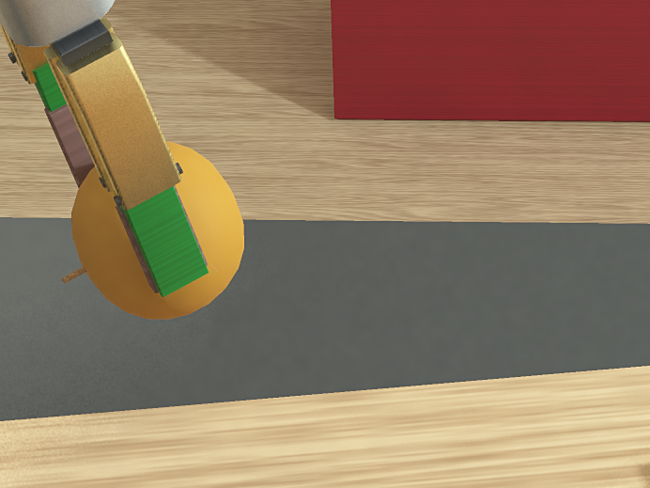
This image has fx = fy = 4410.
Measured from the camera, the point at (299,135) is 11.5 feet away.
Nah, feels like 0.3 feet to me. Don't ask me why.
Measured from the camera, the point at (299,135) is 11.5 feet away.
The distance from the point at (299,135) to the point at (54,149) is 0.6 feet.
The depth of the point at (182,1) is 12 feet.
